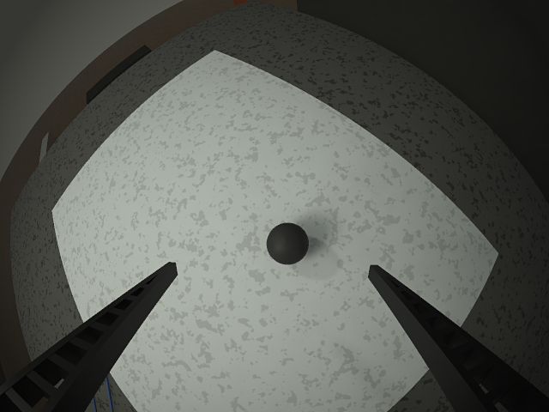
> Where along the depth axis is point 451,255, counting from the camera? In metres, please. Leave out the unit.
0.172
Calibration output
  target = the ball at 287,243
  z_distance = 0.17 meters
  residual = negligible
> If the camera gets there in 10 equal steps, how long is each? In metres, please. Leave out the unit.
0.017
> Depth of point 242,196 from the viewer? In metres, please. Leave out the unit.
0.228
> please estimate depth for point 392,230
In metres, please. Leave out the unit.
0.195
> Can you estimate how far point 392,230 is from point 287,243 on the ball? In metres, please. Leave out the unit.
0.107
